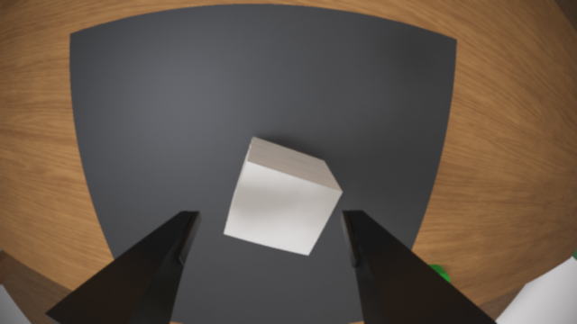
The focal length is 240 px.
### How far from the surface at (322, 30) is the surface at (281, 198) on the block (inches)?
4.7

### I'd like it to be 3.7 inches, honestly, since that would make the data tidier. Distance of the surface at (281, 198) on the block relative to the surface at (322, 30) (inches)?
4.7

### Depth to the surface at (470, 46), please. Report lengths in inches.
6.3

